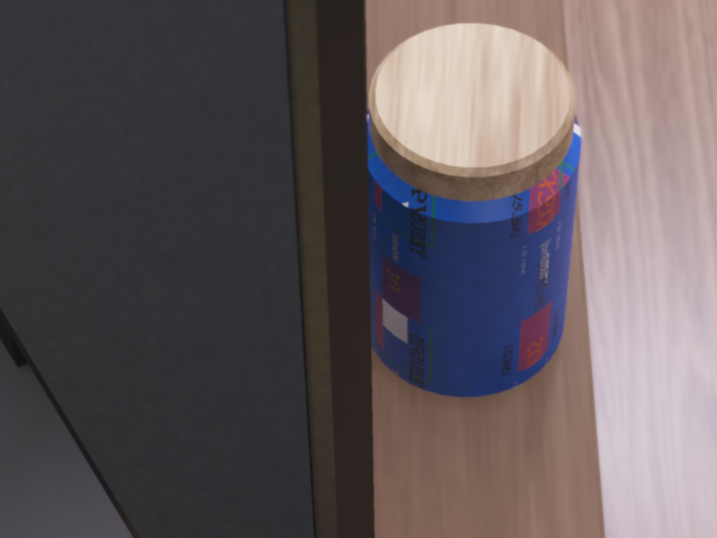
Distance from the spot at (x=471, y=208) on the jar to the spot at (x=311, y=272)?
30.8 cm.

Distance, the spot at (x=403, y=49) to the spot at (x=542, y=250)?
7.5 cm.

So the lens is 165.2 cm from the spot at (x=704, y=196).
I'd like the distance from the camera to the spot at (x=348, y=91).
33.3 cm.

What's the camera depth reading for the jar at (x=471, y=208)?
67.6 cm.

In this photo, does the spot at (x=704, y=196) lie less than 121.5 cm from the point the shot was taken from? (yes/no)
No.

